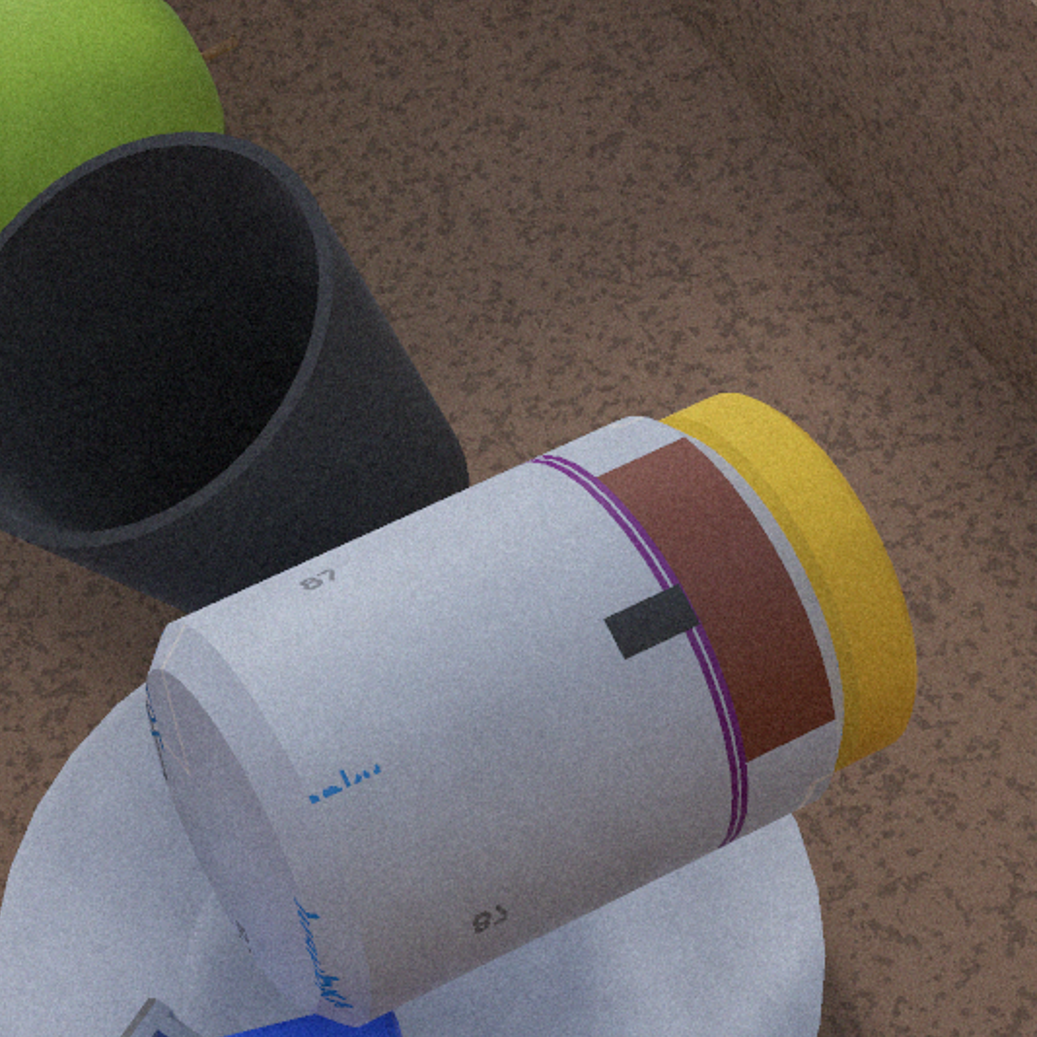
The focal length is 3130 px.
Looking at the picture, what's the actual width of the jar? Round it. 7 cm
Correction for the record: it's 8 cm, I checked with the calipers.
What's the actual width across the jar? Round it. 8 cm
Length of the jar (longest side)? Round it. 14 cm
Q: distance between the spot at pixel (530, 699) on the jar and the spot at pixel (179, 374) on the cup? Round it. 17 cm
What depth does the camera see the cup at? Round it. 71 cm
